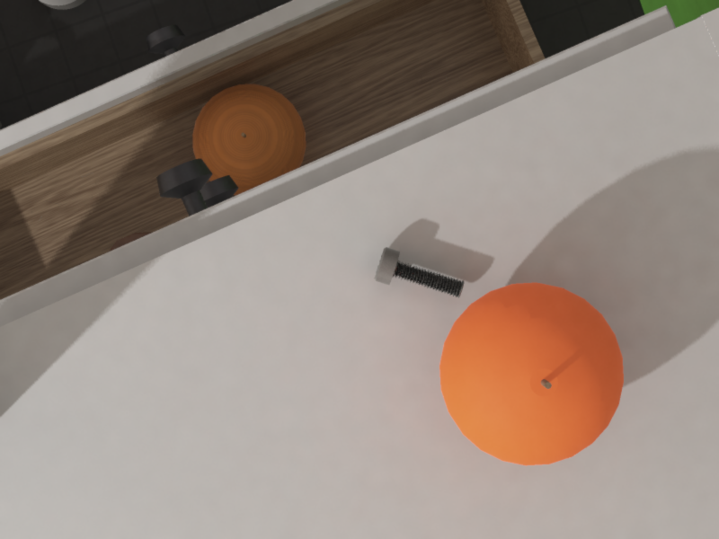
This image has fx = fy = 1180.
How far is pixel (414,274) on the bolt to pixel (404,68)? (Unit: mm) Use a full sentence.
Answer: Taking depth into account, pixel (414,274) on the bolt and pixel (404,68) are 410 mm apart.
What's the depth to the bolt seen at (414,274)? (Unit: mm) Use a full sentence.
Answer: The bolt seen at (414,274) sits 499 mm from the camera.
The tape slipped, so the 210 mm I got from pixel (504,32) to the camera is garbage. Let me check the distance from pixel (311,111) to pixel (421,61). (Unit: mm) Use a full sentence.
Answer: Going straight from pixel (311,111) to pixel (421,61) covers 90 mm.
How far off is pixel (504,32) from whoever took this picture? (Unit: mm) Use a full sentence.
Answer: Seen from the camera, pixel (504,32) lies at a depth of 846 mm.
